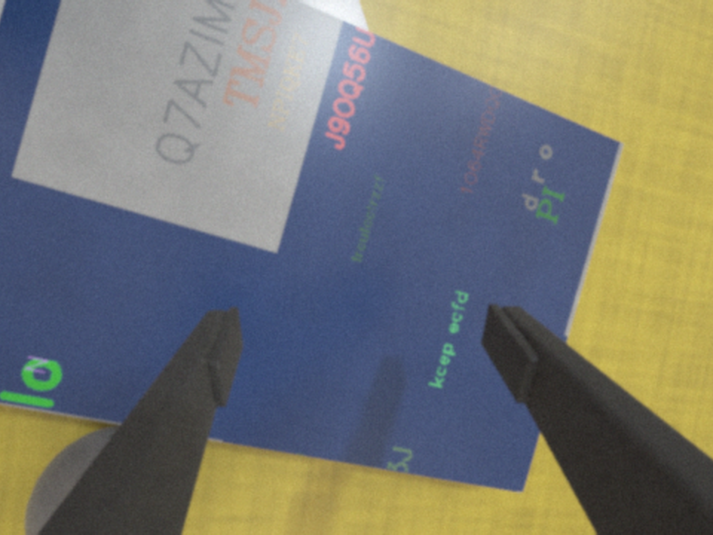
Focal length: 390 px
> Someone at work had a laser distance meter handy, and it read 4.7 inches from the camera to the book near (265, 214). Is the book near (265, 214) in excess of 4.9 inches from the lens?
No
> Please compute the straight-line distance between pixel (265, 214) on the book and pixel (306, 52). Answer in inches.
2.1 inches
